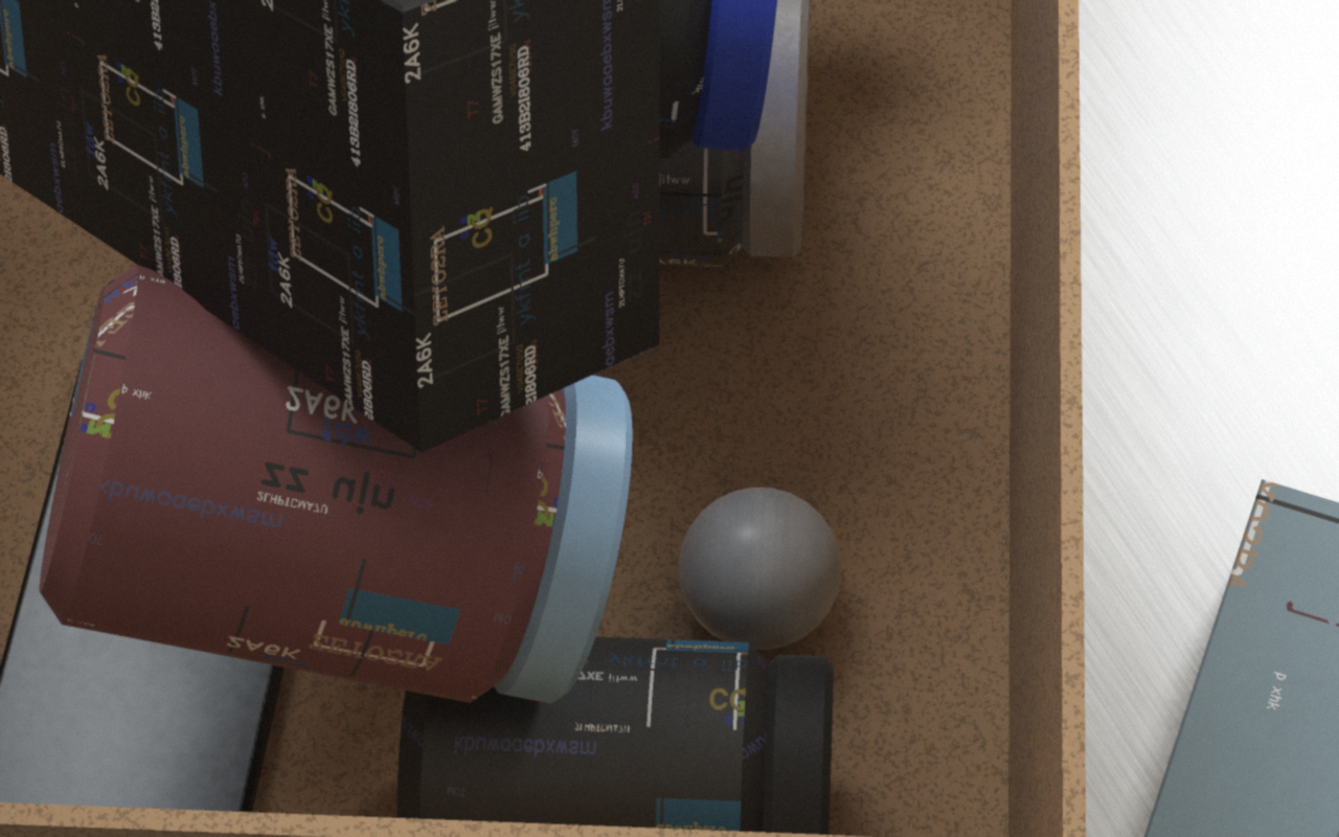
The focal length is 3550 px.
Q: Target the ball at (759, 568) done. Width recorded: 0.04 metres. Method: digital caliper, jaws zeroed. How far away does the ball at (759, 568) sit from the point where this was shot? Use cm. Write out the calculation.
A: Real size = 4.0 cm (given)
Endpoints: (681, 547), (838, 587)
Size in pixels = √((838 - 681)² + (587 - 547)²) = 162 px
Distance from the camera = focal length · real size / size in pixels = 3550 · 4.0 / 162 = 87.7 cm
